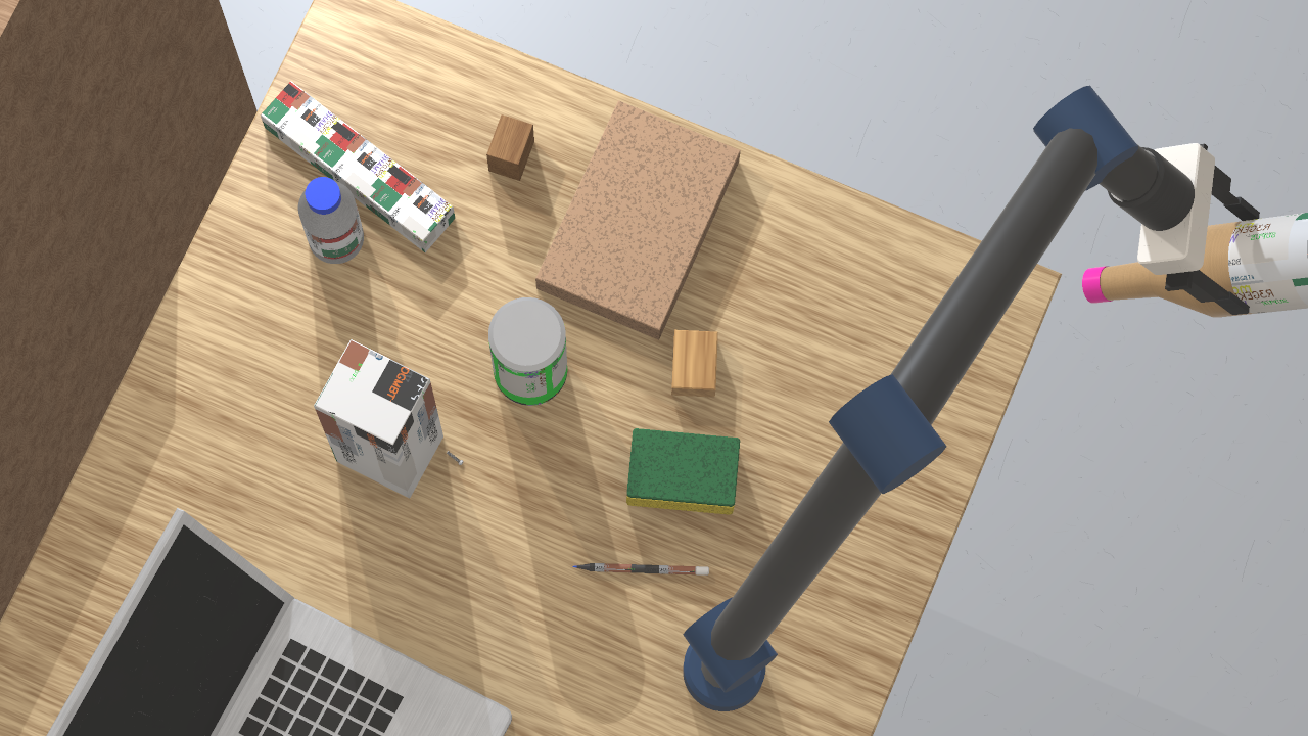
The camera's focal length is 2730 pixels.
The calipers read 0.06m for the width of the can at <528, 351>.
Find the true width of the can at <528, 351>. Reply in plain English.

The can at <528, 351> has a width of 0.06m.

